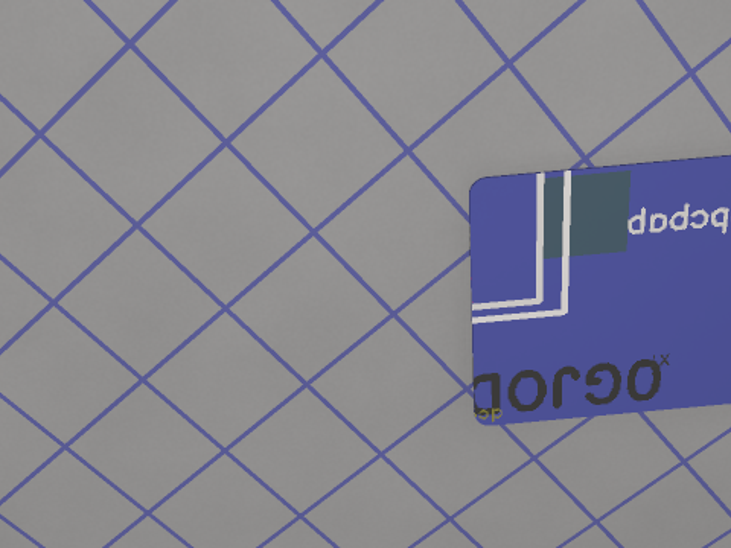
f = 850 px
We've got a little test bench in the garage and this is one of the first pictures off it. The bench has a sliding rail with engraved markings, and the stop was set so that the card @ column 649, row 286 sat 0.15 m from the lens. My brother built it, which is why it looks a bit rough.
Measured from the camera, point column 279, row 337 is 0.15 m away.
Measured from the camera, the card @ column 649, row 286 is 0.15 m away.
